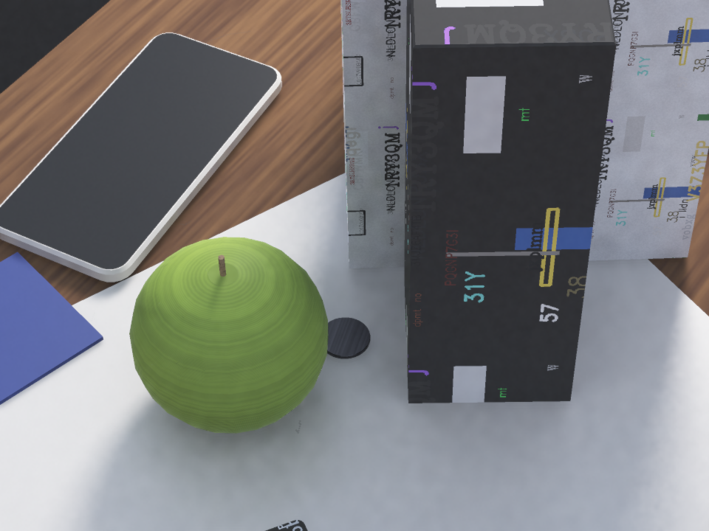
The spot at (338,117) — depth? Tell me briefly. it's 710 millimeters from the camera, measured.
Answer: 710 millimeters from the camera.
